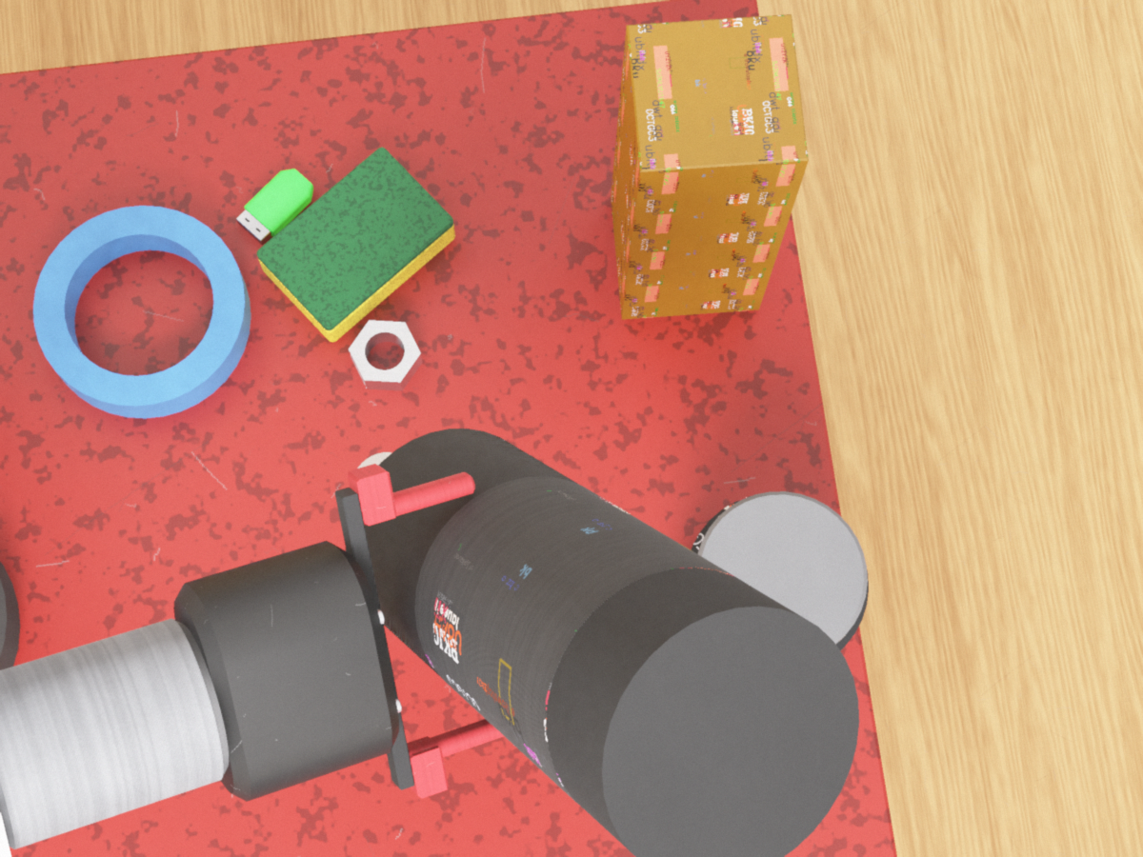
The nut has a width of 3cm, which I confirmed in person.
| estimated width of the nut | 3cm |
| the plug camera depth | 99cm |
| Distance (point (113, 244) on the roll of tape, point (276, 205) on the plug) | 8cm |
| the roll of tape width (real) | 10cm |
